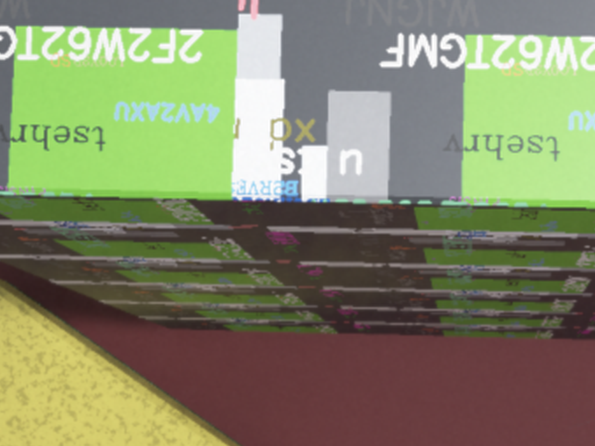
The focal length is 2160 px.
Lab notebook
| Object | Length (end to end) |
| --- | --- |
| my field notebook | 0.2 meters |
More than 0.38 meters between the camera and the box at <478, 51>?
No
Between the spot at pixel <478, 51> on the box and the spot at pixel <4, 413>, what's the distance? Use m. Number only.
0.307
